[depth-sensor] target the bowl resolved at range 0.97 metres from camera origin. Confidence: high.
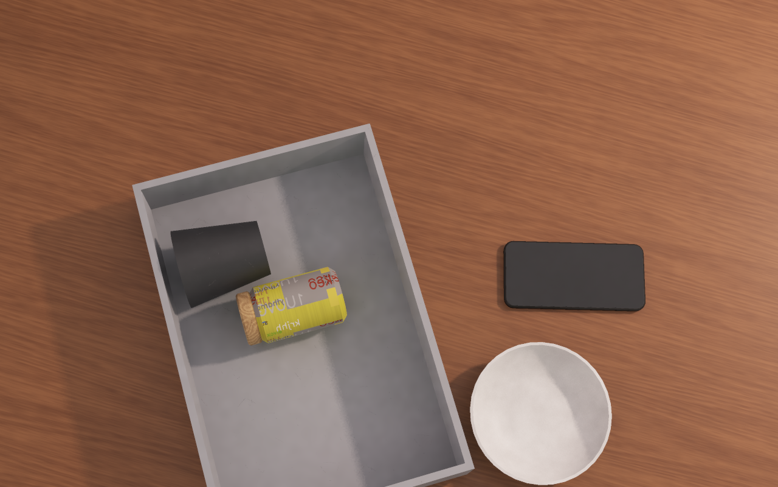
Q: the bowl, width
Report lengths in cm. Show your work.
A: Depth ≈ 97.0 cm (from the question)
Opposite edges: (490, 362), (591, 464)
Span in pixels = √((591 - 490)² + (464 - 362)²) = 144 px
Focal length ≈ 1210 px
Actual span = depth · span in pixels / focal length = 97.0 · 144 / 1210 = 11.5 cm
